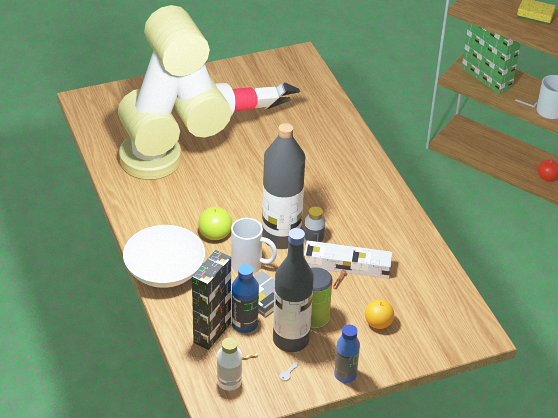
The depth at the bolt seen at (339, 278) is 280 centimetres.
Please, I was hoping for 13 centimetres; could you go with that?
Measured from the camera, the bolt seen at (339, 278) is 280 centimetres away.
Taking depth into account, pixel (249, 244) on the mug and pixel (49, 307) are 114 centimetres apart.
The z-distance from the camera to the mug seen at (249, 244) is 275 centimetres.
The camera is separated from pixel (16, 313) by 368 centimetres.
